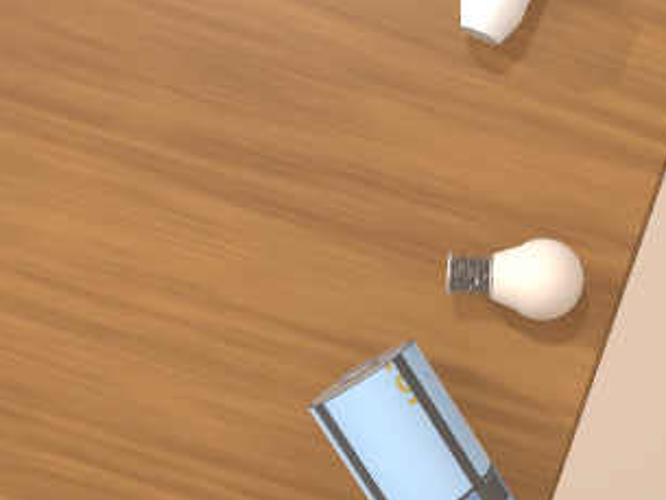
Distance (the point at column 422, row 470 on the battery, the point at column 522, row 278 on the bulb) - 5.5cm.
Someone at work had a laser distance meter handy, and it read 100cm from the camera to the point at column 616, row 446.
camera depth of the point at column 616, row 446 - 100cm.
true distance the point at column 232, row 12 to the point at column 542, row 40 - 8.1cm.
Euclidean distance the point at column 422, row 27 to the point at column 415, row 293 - 6.9cm.
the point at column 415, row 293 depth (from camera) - 25.4cm.
